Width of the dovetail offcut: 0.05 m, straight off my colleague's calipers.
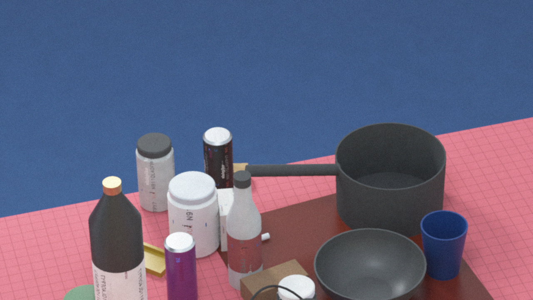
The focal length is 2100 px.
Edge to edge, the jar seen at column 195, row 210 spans 0.09 m.
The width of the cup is 0.07 m.
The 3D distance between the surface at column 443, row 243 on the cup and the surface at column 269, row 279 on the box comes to 0.31 m.
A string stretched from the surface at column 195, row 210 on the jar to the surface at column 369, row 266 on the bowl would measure 0.32 m.
